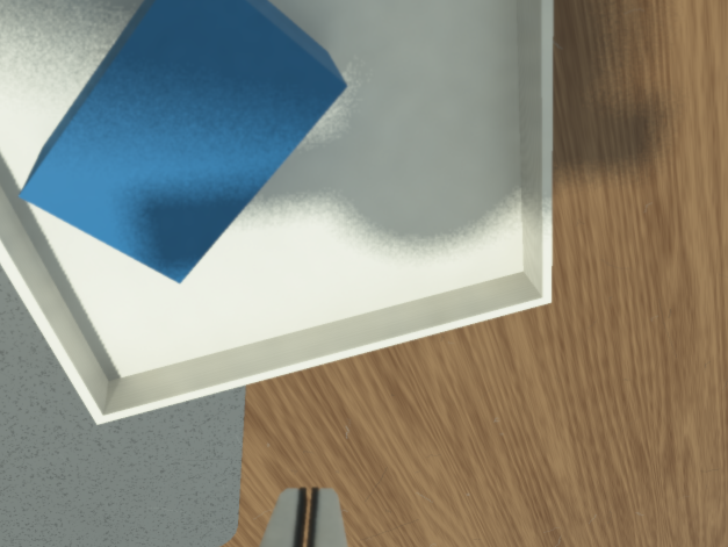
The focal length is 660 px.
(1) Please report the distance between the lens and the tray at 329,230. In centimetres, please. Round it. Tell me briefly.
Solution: Depth: 22 centimeters.
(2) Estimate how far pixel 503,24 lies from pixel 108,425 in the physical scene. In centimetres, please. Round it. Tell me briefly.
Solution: It's about 20 centimeters.
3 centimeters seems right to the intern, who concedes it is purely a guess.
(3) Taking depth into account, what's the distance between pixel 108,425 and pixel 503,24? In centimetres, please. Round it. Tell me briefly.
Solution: 20 centimeters
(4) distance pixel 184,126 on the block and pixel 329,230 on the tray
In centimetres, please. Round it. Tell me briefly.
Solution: Approximately 7 centimeters.
